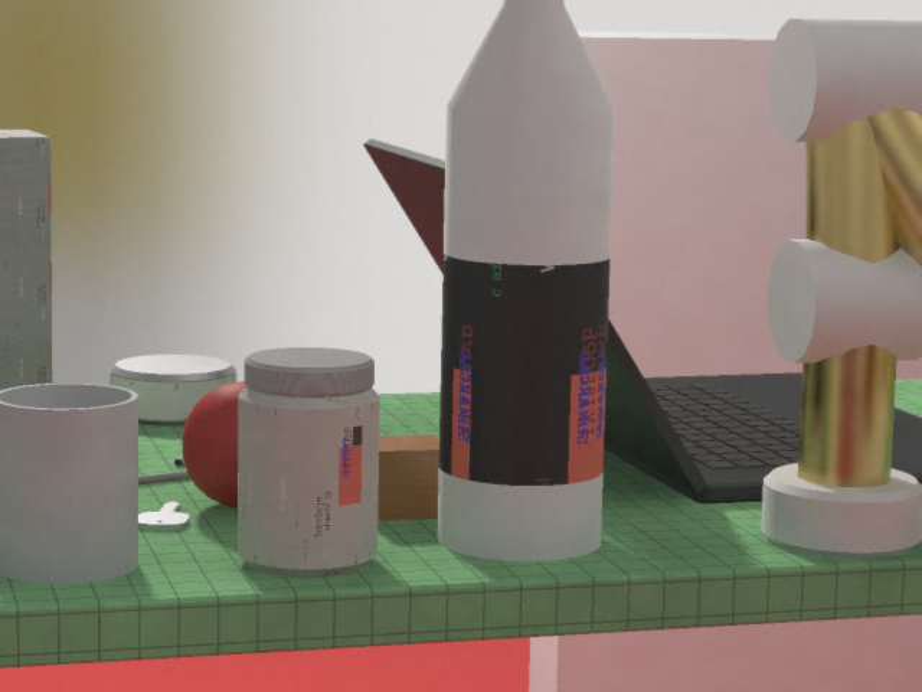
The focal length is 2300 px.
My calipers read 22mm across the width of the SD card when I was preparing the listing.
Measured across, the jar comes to 70mm.
